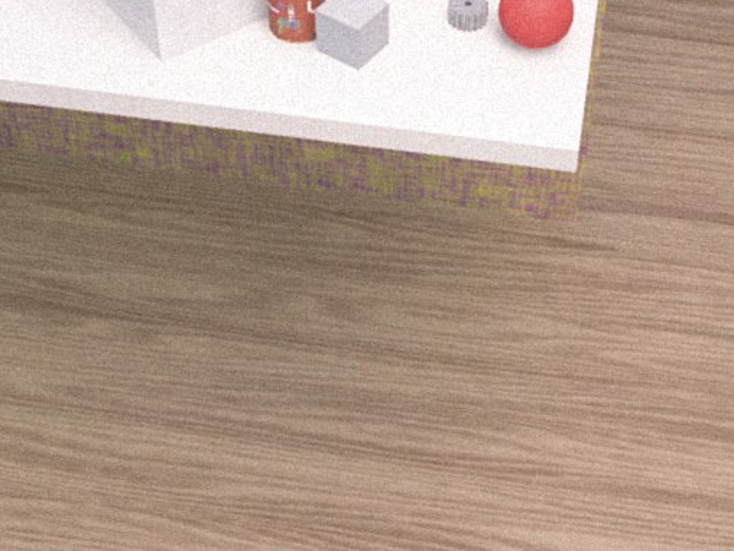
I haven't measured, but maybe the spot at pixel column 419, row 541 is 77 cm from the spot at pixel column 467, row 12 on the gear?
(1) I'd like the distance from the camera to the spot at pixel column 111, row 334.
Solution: About 234 cm
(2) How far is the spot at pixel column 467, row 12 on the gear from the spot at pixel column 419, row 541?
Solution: About 97 cm
